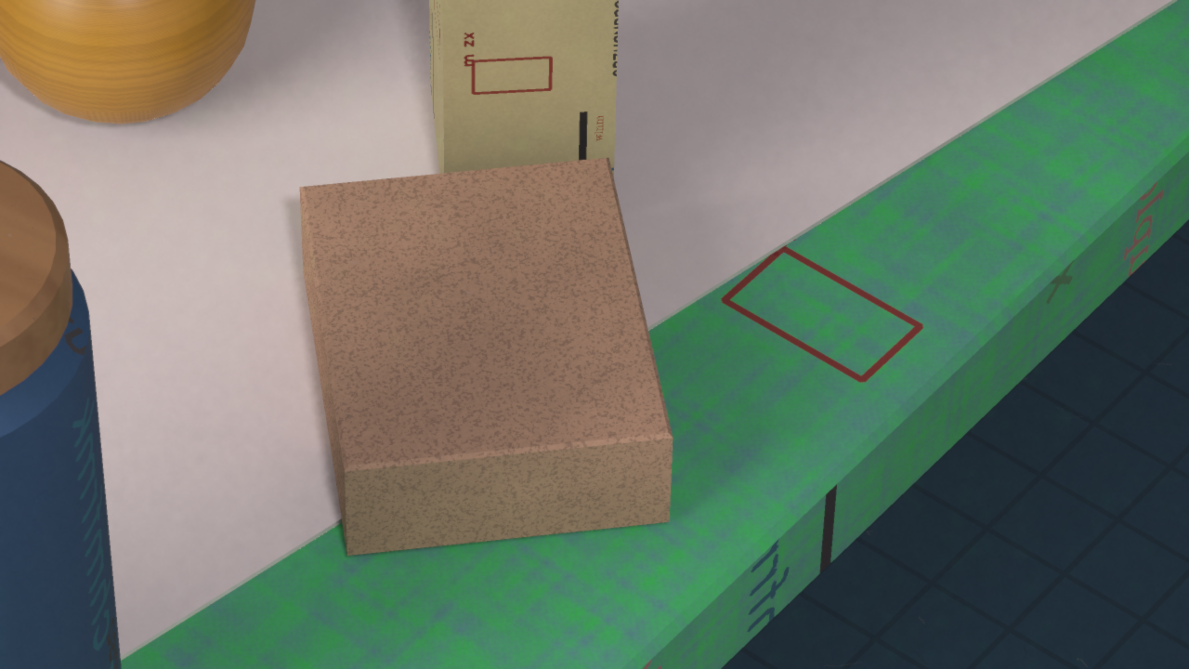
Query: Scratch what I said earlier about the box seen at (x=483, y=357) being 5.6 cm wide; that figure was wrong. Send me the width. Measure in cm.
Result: I'd say 6.8 cm.
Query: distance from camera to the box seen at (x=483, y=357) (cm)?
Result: 91.7 cm, roughly.
